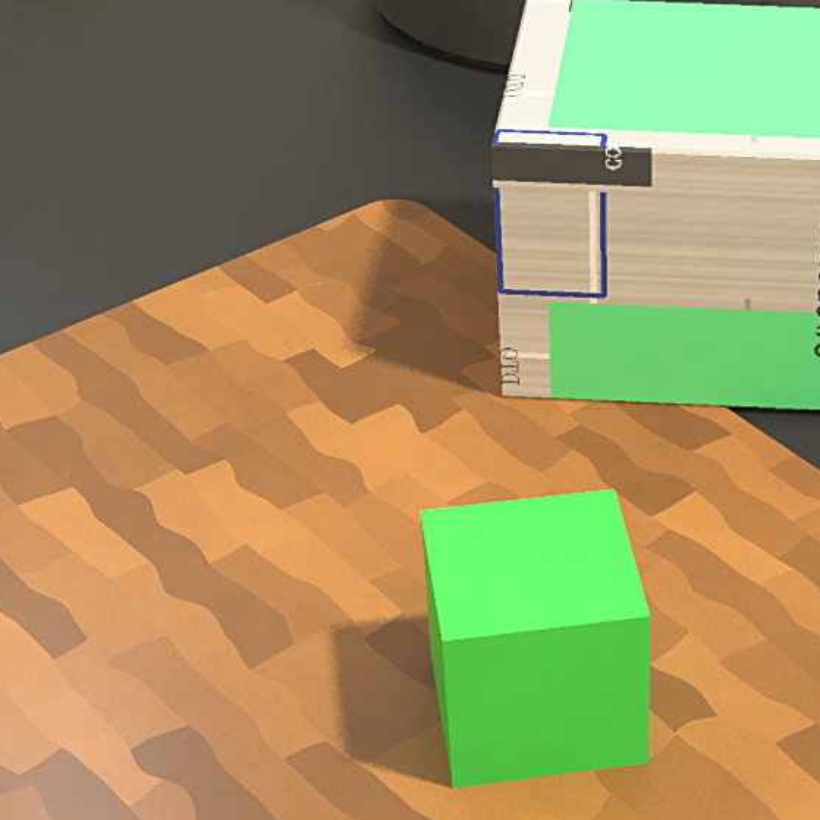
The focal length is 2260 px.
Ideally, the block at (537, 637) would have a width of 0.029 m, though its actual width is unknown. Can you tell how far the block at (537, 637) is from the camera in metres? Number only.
0.401
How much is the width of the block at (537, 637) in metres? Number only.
0.039
